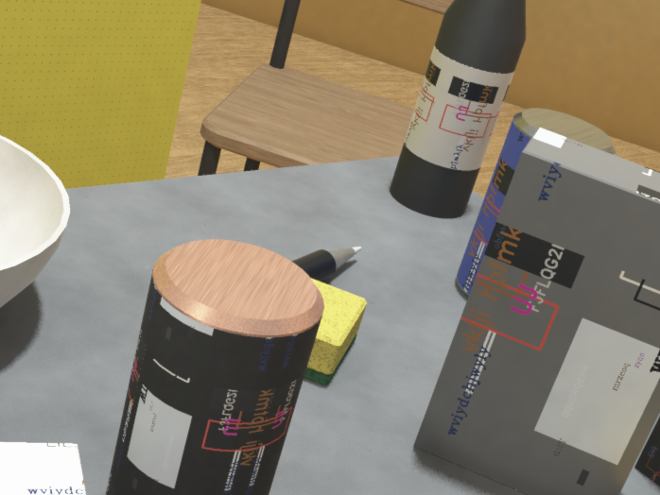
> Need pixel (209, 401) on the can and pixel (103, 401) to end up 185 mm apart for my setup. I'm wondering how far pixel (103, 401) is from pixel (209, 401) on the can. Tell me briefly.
Roughly 144 mm in a straight line.
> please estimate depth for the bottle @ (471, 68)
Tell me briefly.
It's 793 mm away.
